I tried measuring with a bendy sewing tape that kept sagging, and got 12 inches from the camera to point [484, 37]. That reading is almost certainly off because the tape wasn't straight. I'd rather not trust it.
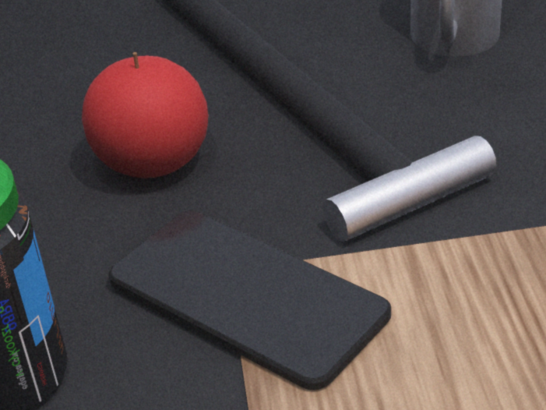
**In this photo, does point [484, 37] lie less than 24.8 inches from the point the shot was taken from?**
Nope.

